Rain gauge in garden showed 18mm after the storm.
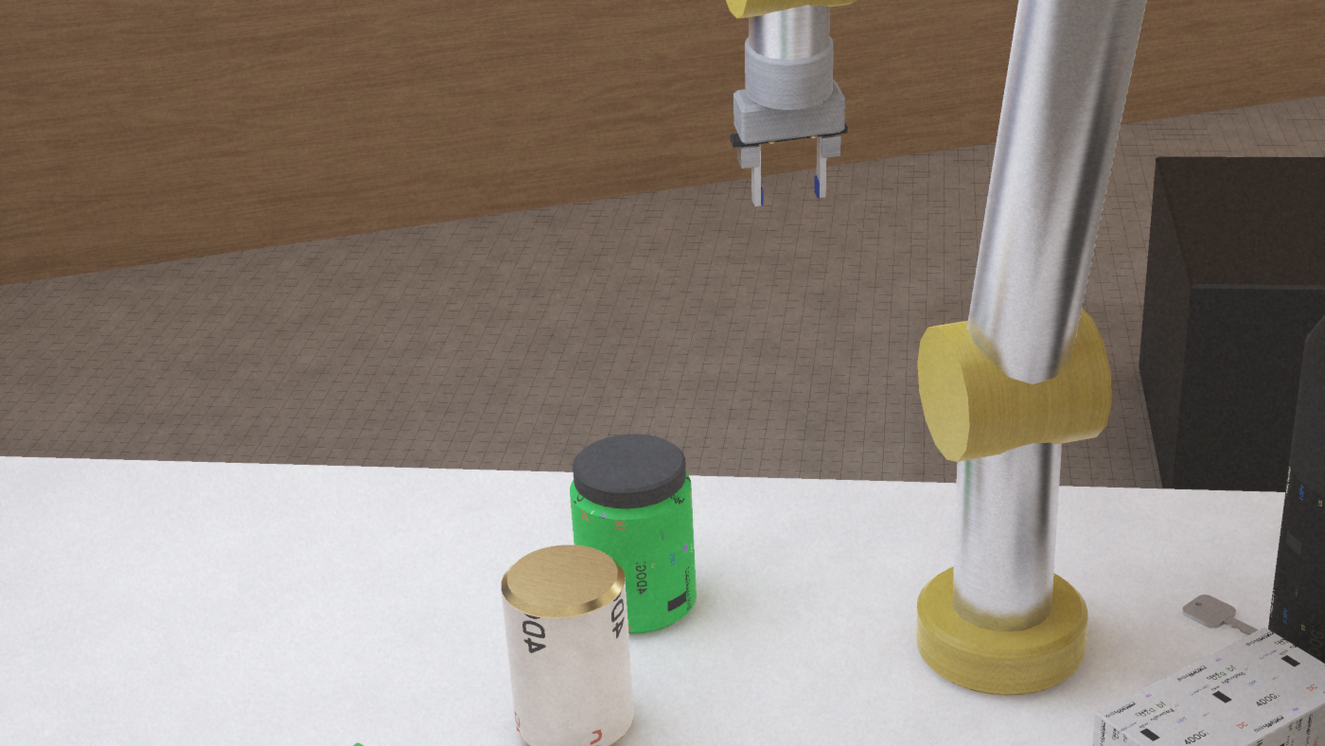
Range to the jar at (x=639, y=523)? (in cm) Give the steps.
True size ~ 13.0 cm
Edge pixels: (627, 435), (637, 632)
Apparent size = sqrt((637 - 627)**2 + (632 - 435)**2) = 197 px
Focal length ~ 1870 px
Distance = focal length * true size / apparent size = 1870 * 13.0 / 197 = 123.4 cm
